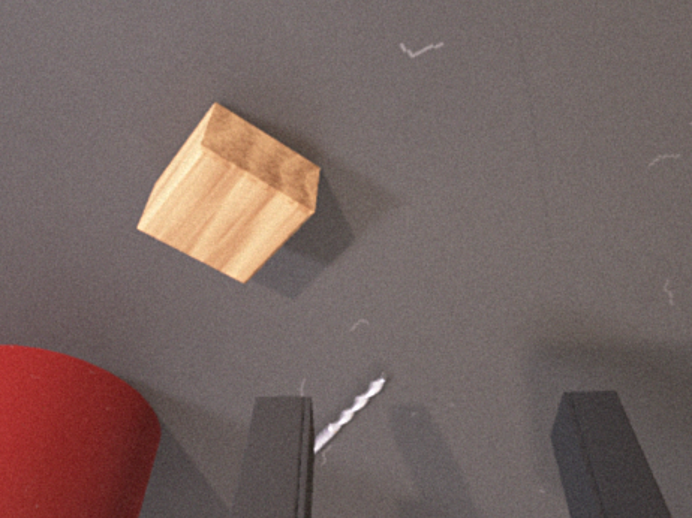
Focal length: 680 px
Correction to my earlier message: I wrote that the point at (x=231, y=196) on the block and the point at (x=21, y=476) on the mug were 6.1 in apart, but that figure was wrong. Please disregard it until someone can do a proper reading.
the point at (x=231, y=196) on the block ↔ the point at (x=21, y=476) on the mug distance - 3.8 in
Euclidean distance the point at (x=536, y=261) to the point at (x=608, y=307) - 1.1 in
